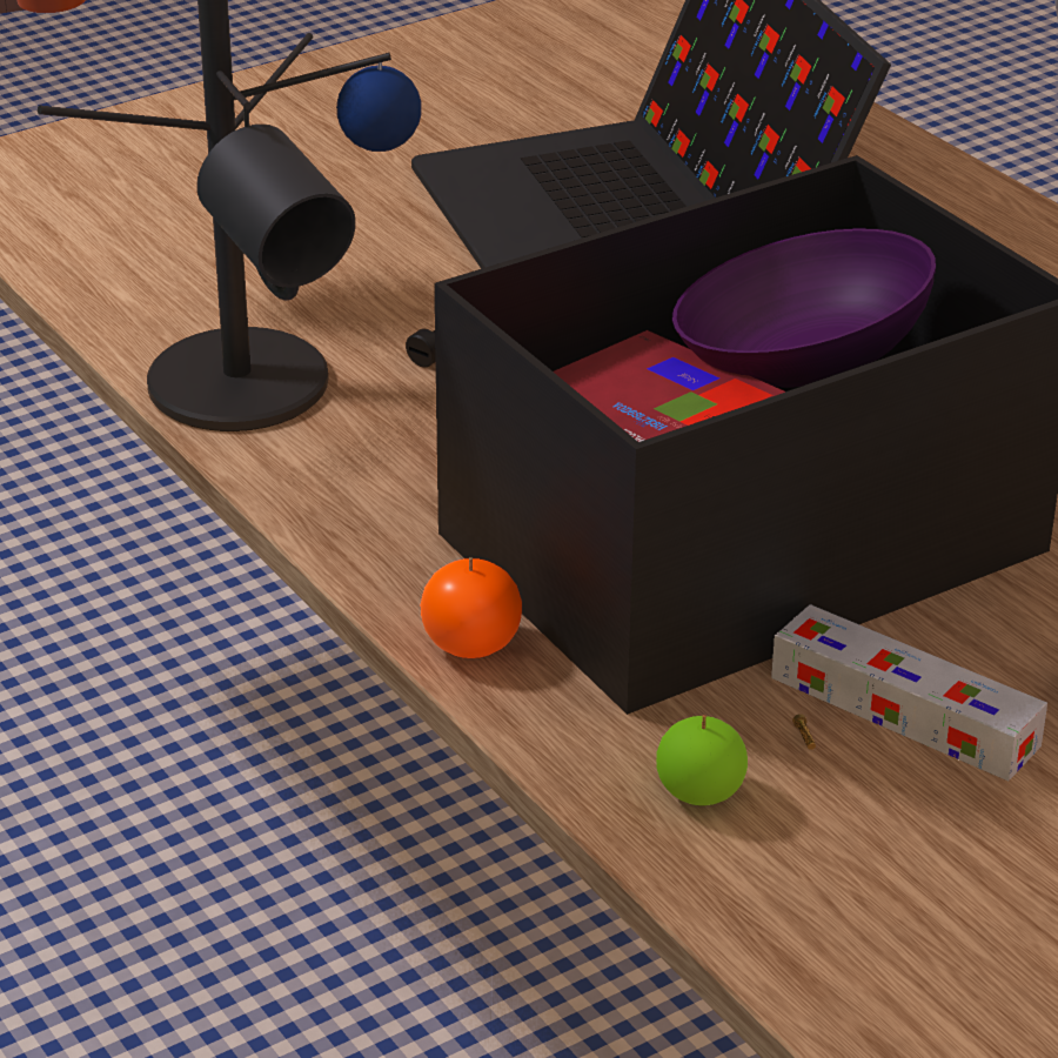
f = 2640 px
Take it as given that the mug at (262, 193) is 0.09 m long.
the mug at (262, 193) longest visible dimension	0.09 m.
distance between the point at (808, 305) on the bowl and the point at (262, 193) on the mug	0.31 m.
